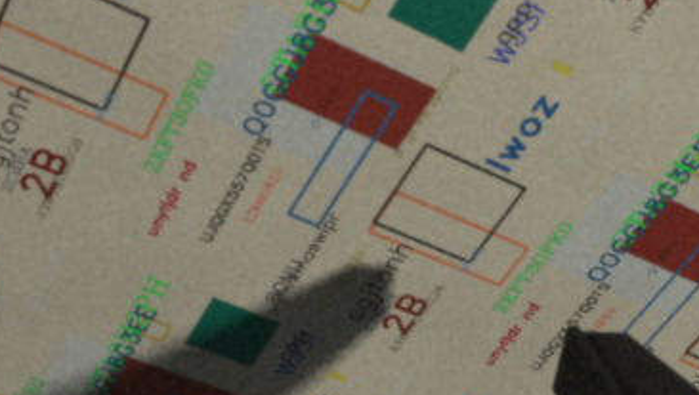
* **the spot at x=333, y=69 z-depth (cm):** 10
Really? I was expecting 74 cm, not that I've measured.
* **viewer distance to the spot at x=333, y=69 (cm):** 10
